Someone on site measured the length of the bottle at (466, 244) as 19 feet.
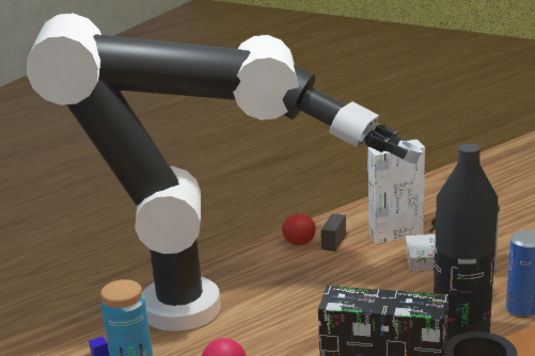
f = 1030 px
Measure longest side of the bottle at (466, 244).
Roughly 0.9 feet. The 19 feet figure must have the wrong number or unit.
